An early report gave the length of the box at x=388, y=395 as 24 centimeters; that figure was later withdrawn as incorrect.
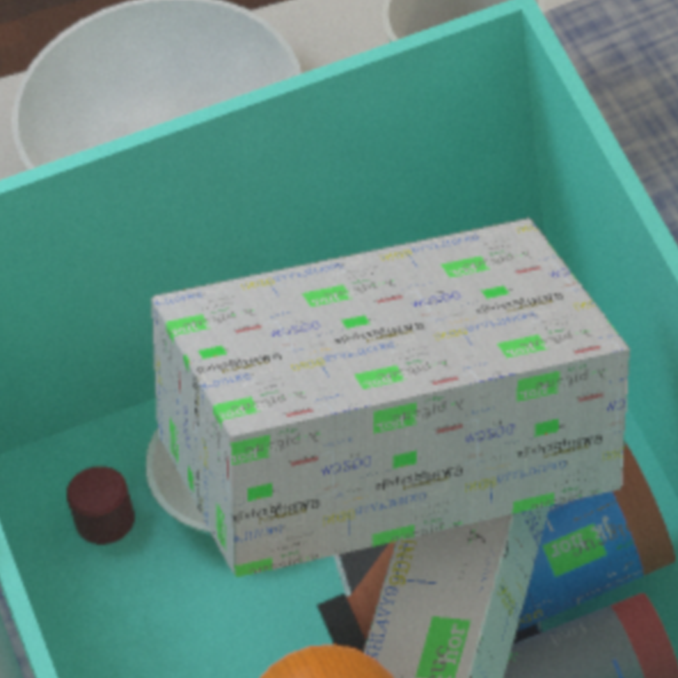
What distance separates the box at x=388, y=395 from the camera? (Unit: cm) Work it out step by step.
Actual span ≈ 19.0 cm
Opposite edges: (163, 444), (624, 345)
Span in pixels = √((624 - 163)² + (444 - 345)²) = 472 px
Focal length ≈ 3260 px
Depth = focal length · actual span / span in pixels = 3260 · 19.0 / 472 = 131.2 cm
